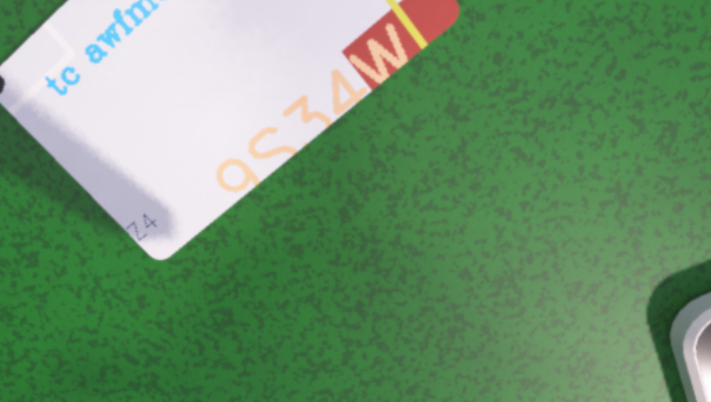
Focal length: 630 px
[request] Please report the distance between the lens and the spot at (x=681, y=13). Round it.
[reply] 5 inches
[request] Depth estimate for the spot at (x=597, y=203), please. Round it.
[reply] 6 inches
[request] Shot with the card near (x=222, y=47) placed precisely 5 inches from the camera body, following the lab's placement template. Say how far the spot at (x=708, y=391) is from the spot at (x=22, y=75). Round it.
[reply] 7 inches
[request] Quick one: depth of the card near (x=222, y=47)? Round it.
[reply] 5 inches
